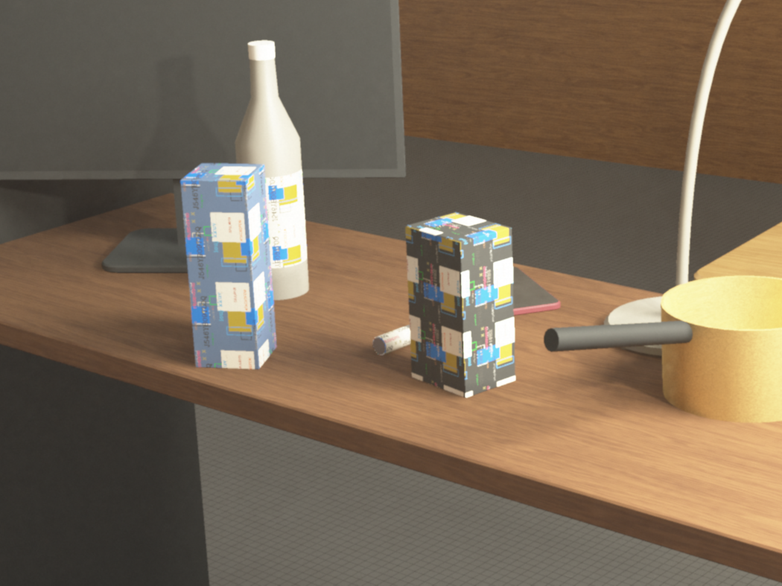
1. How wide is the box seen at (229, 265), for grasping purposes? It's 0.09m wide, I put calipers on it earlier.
0.09m, going by the figure you gave.
